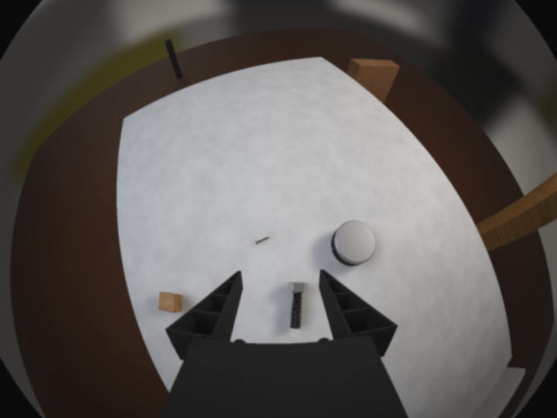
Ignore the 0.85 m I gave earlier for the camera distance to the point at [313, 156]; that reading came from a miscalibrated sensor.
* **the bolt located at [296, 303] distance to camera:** 0.3 m
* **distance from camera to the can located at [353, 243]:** 0.33 m
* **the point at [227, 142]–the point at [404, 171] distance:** 0.48 m
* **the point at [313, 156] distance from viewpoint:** 0.45 m
